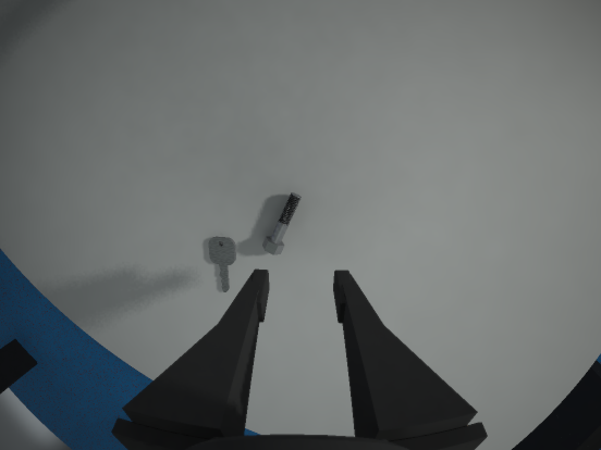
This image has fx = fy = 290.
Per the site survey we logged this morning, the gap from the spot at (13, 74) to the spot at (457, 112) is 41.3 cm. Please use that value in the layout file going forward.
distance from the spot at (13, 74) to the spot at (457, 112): 41.3 cm
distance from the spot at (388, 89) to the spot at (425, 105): 2.2 cm
